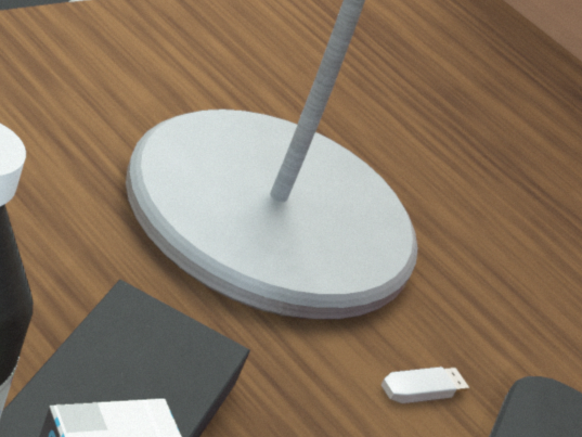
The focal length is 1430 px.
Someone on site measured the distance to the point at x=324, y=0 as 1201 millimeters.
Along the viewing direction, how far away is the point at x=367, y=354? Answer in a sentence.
That's 855 millimeters.
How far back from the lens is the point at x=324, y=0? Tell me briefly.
Depth: 1201 millimeters.
